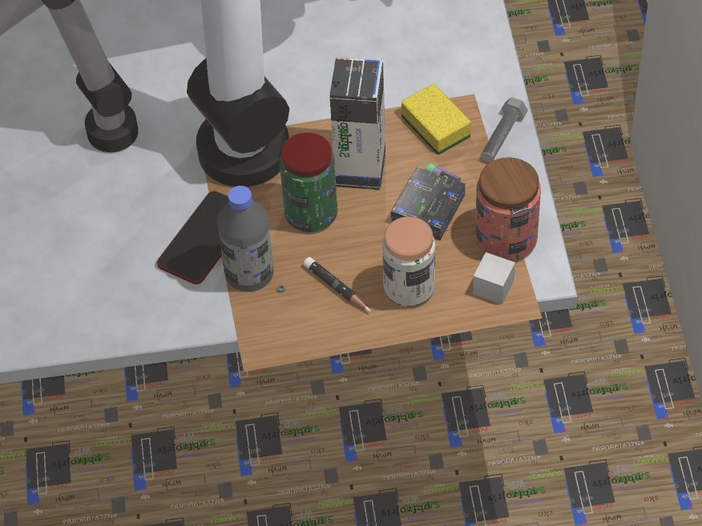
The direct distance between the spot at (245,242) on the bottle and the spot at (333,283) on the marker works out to 0.15 m.
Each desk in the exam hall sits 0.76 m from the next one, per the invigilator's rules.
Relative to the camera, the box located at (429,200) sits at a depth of 2.78 m.
